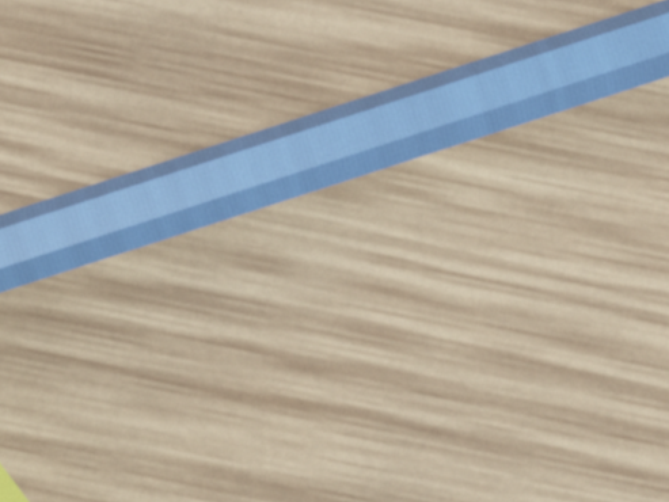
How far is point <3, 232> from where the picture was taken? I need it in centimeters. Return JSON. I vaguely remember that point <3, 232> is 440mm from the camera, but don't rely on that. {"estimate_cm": 43.5}
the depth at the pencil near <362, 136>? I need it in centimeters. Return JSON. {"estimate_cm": 43.6}
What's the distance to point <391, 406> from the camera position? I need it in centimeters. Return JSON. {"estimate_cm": 43.9}
